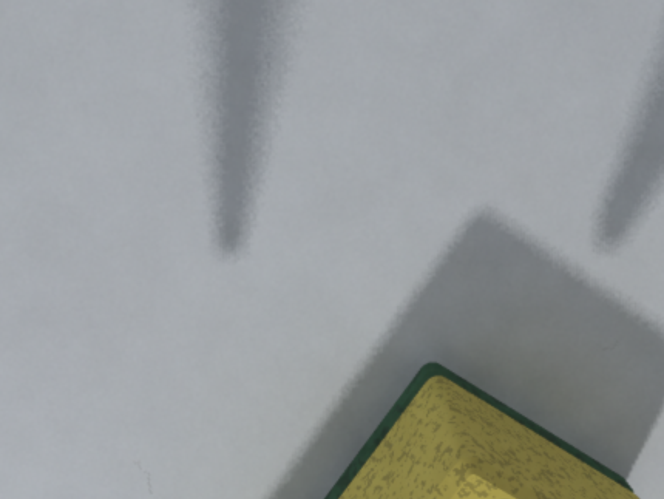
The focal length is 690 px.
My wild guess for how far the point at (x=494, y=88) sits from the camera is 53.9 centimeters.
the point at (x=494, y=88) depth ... 13.5 centimeters
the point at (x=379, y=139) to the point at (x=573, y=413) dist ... 7.5 centimeters
